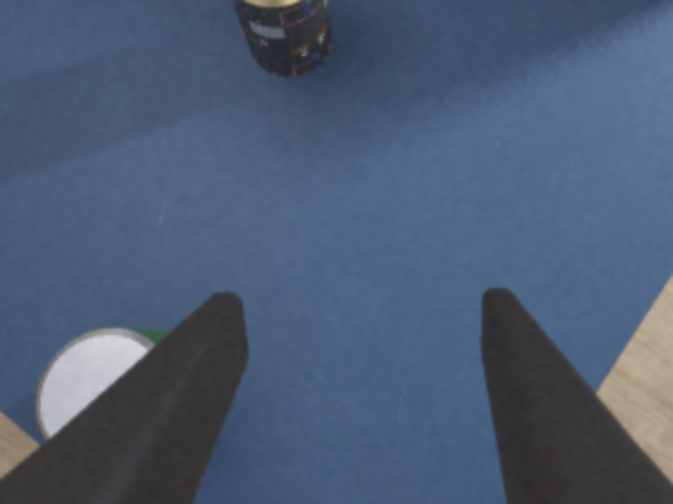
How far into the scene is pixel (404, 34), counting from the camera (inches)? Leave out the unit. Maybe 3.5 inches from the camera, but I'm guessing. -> 20.4
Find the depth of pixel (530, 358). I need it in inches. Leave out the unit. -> 3.7
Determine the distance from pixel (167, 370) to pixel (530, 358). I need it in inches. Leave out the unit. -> 2.1
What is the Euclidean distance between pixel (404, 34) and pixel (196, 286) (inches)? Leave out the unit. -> 10.2
